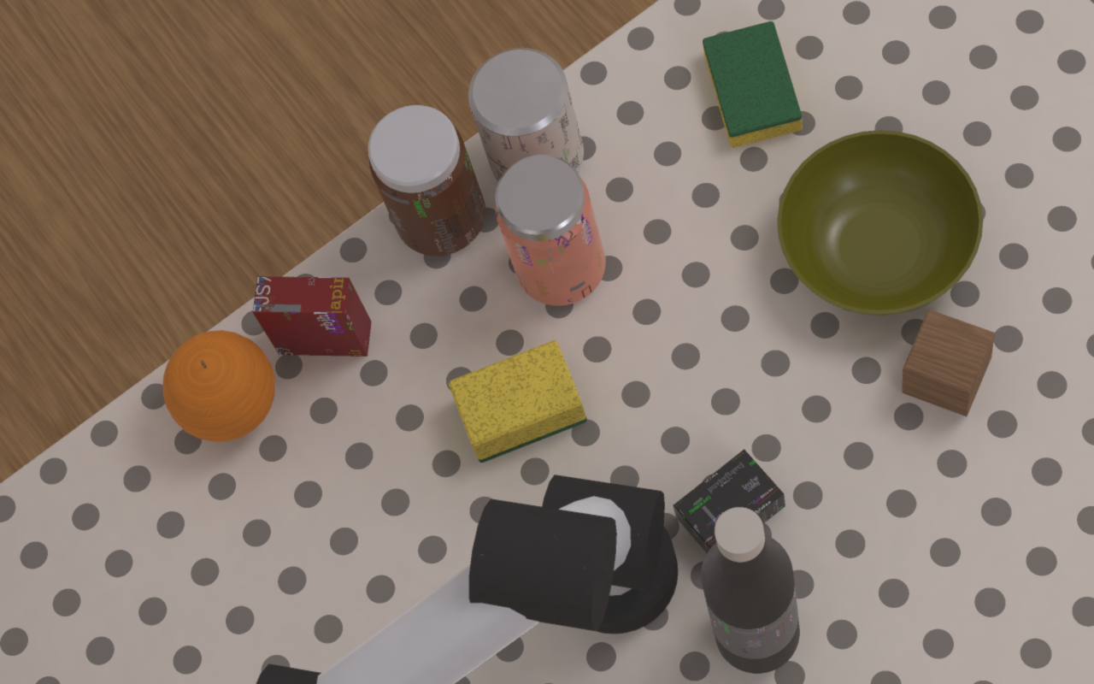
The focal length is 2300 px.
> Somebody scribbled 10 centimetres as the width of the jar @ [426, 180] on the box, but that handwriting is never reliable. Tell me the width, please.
about 7 centimetres
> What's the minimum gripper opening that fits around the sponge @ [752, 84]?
about 6 centimetres
